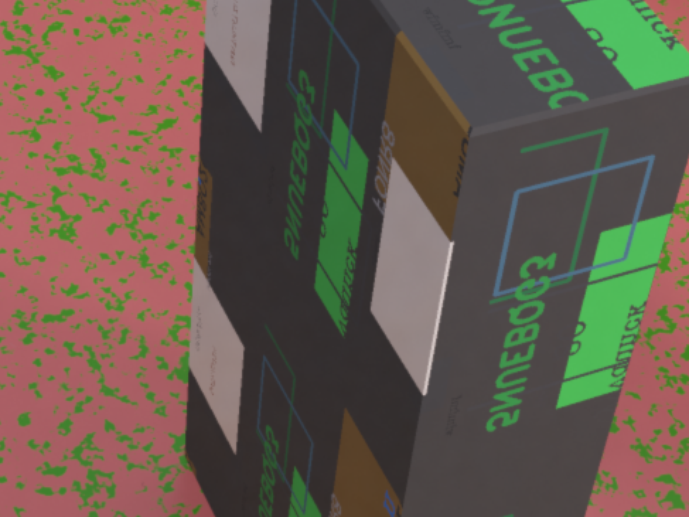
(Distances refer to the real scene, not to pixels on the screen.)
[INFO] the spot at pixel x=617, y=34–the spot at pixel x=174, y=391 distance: 7.9 inches
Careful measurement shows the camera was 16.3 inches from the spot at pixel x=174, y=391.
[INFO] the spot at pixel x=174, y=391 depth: 16.3 inches
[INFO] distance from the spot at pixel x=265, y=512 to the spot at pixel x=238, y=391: 0.9 inches
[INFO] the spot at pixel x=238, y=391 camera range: 14 inches
